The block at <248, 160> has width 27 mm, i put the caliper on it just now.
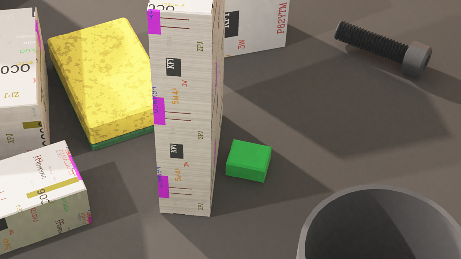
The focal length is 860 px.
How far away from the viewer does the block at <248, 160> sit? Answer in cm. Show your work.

True span = 2.7 cm (your figure)
Endpoints: (228, 156), (268, 164)
Span in pixels = √((268 − 228)² + (164 − 156)²) = 41 px
Distance from the camera = focal length × true span / span in pixels = 860 × 2.7 / 41 = 56.6 cm
